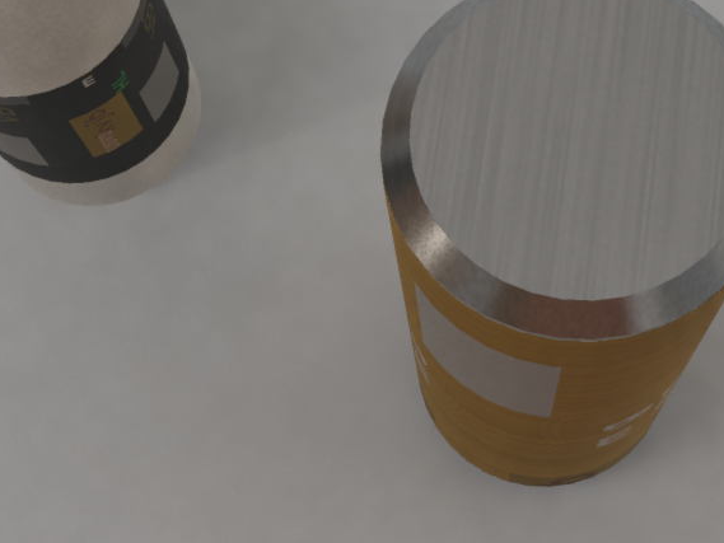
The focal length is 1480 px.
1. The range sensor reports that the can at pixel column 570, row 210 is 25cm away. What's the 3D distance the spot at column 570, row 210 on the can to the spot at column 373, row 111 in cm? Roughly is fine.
21
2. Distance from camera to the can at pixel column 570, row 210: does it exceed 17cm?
yes
